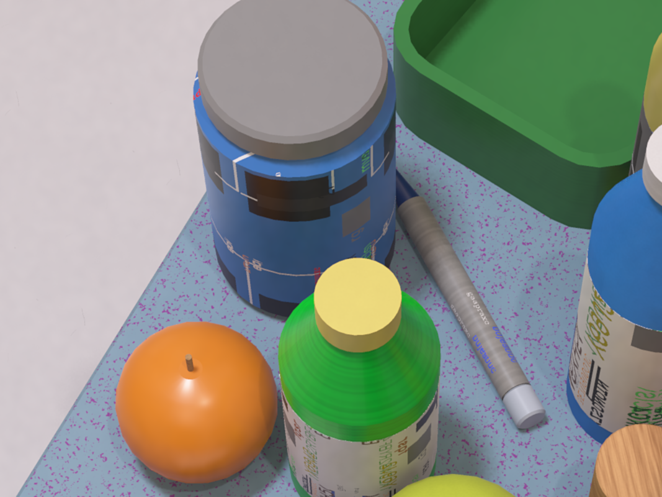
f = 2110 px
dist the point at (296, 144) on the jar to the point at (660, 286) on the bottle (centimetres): 14
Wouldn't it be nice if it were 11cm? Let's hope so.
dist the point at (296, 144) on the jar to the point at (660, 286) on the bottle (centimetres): 14
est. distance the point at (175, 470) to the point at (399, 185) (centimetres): 17
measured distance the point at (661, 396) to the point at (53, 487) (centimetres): 24
